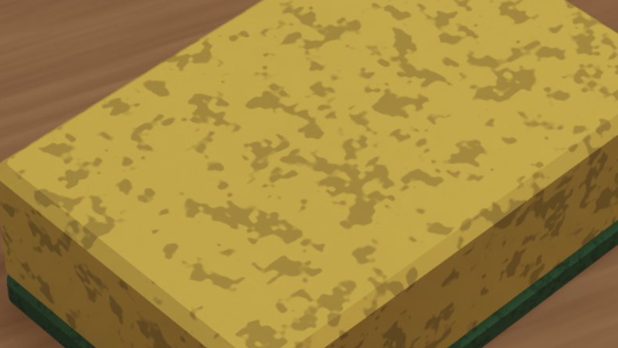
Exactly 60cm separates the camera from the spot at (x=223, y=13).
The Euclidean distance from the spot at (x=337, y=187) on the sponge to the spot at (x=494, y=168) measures 3cm.
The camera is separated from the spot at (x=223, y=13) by 60cm.
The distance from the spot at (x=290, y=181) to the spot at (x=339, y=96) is 3cm.
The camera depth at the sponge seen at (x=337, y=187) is 50cm.
